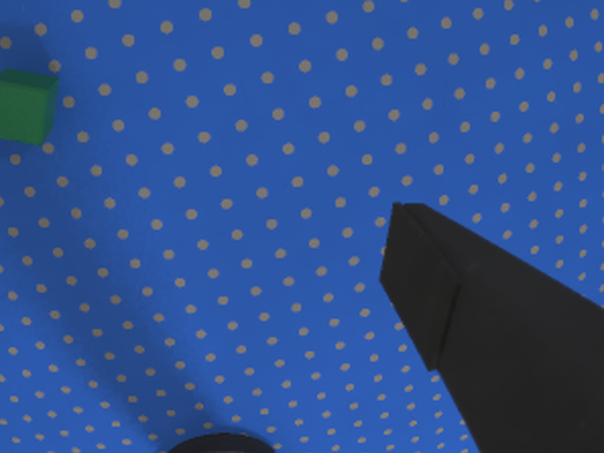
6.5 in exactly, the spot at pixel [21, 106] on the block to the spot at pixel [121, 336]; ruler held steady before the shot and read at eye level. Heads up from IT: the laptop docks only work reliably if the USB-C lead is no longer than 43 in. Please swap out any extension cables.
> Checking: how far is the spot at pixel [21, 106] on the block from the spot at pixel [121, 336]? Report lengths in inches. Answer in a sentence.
The stated value is 6.5 in.
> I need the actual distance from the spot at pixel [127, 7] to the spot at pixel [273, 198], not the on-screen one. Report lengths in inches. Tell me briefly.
Straight line: 5.2 in.
